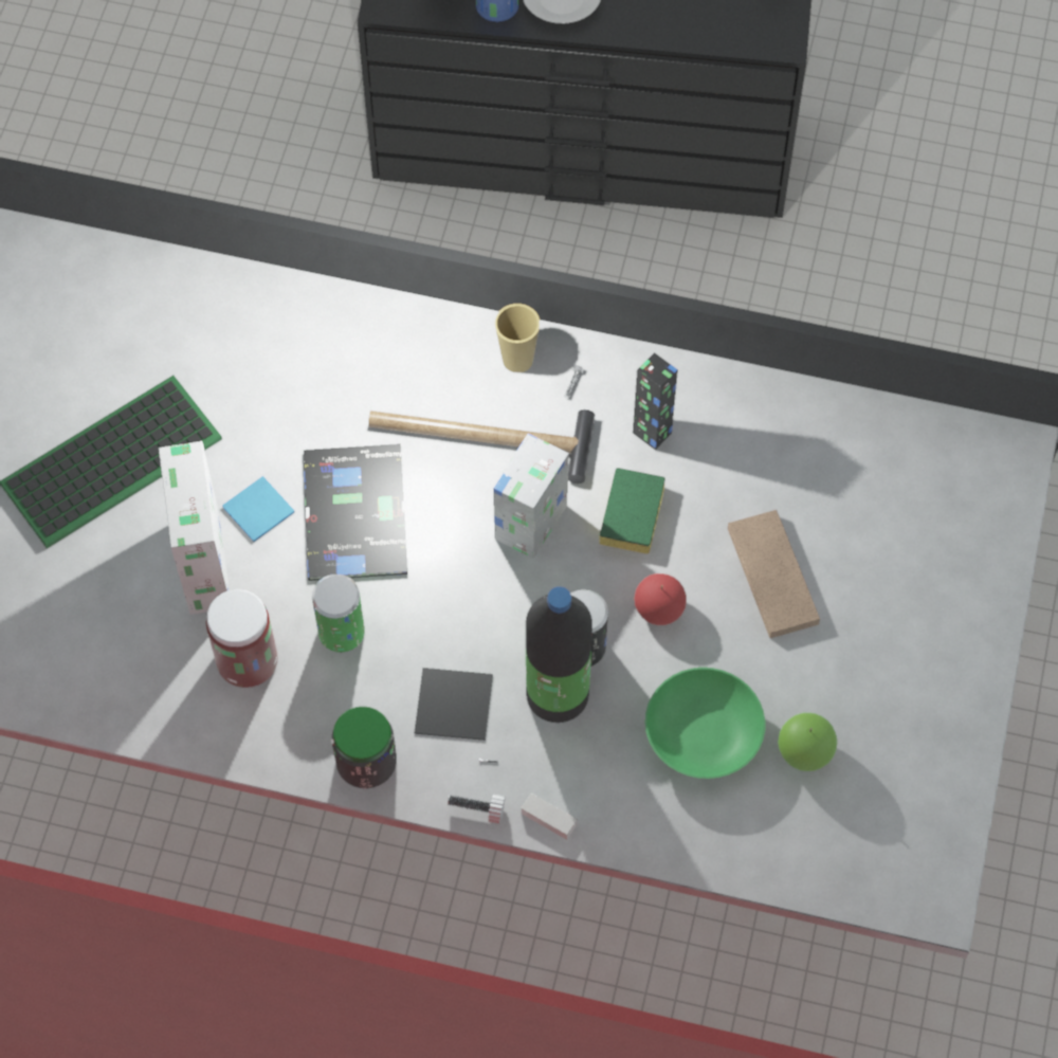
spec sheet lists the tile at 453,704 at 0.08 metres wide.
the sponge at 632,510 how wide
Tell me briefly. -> Width-wise, the sponge at 632,510 comes in at 0.06 metres.
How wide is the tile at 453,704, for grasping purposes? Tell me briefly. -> Edge to edge, the tile at 453,704 spans 0.08 metres.
